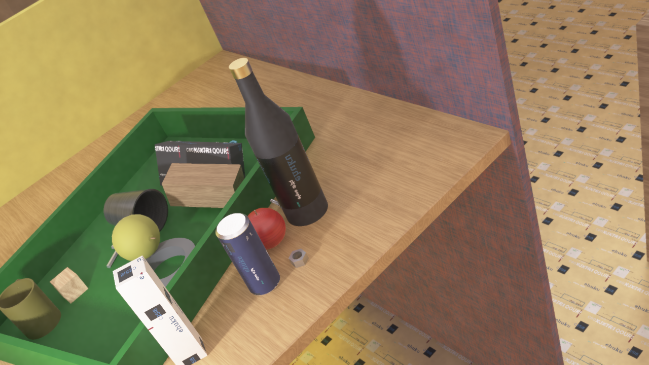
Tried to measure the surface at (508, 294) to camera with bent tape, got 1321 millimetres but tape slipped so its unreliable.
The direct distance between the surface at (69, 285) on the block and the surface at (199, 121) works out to 442 millimetres.
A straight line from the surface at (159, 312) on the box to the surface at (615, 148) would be 1939 millimetres long.
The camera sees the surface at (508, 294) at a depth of 1498 millimetres.
